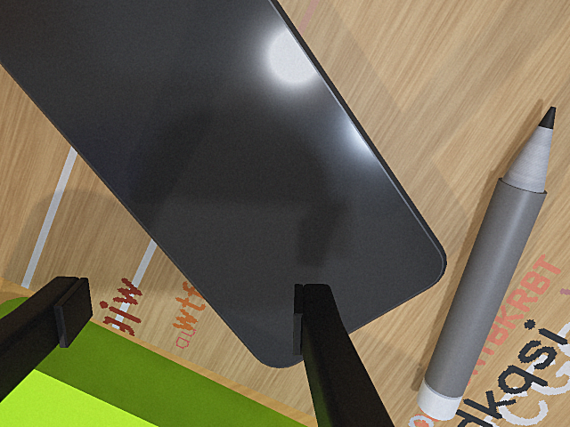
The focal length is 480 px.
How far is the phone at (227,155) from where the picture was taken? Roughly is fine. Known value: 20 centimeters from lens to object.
20 centimeters.
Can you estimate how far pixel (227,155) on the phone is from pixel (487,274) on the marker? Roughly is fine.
12 centimeters.
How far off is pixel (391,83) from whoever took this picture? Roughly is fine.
20 centimeters.
